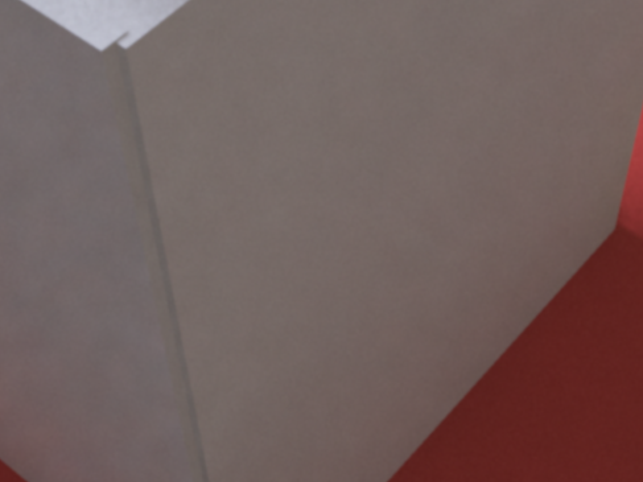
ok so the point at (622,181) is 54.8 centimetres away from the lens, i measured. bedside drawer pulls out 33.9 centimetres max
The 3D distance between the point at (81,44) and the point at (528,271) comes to 28.7 centimetres.
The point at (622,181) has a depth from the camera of 54.8 centimetres.
